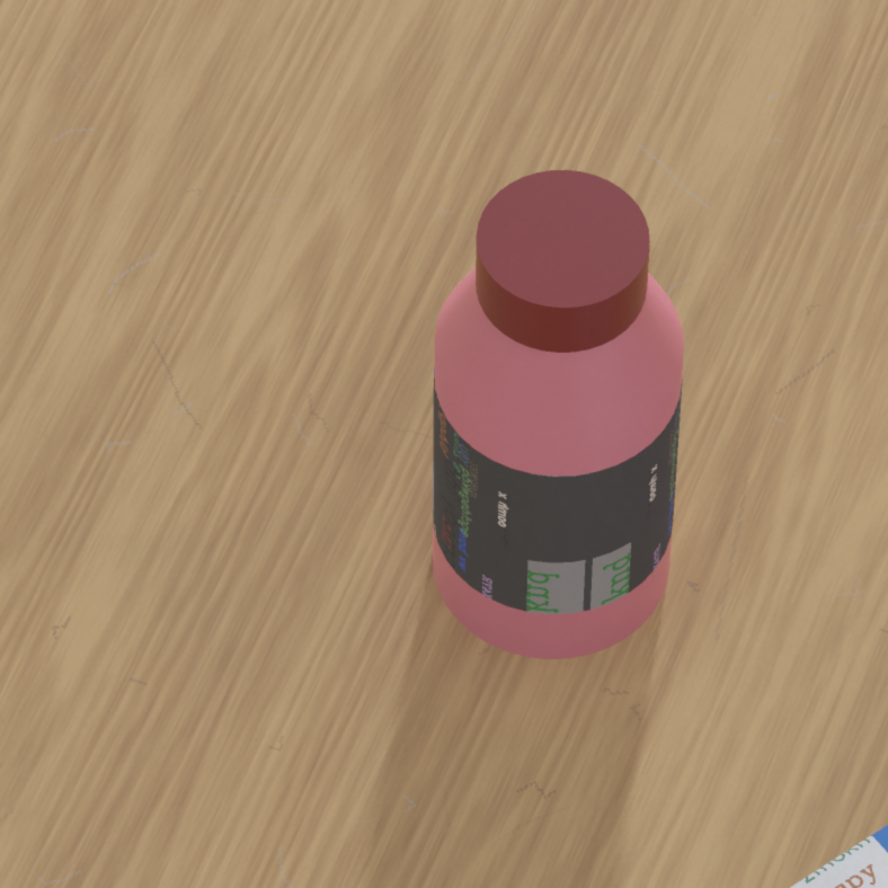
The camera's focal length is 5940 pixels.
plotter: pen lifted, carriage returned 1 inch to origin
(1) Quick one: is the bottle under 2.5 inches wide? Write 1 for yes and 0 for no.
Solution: 1
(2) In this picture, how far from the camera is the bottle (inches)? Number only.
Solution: 40.8
